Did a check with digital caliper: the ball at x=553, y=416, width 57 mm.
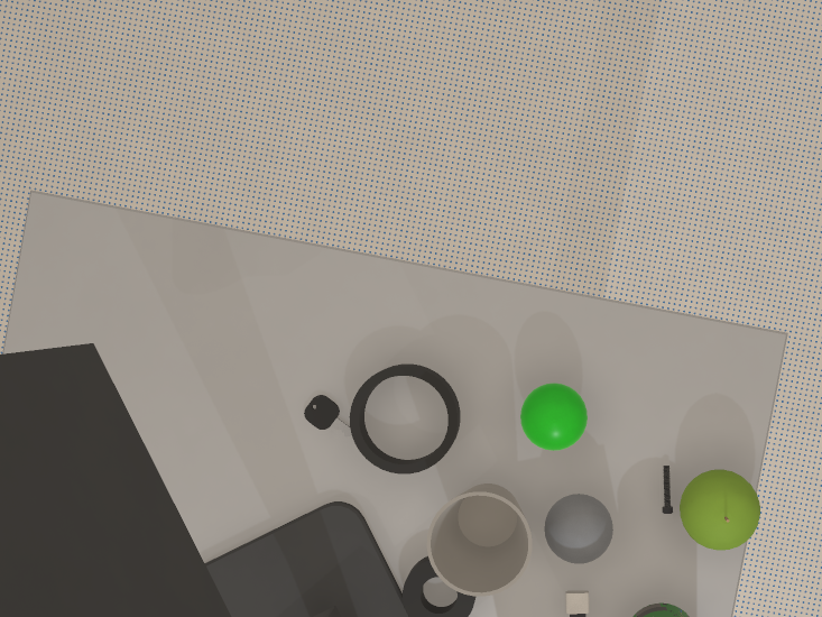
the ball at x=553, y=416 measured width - 57 mm
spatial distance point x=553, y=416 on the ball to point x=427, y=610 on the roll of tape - 216 mm
